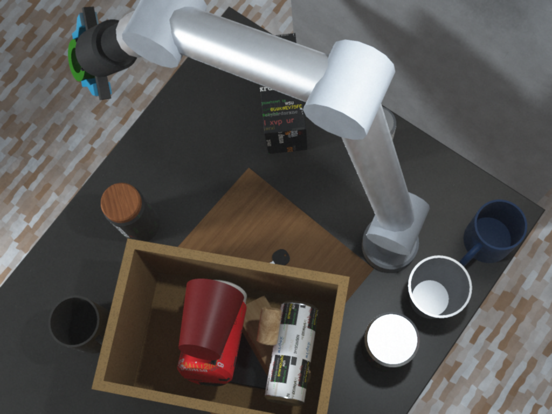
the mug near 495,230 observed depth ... 122 cm
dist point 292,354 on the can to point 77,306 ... 34.5 cm
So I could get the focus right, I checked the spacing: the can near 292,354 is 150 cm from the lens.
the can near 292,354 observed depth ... 150 cm
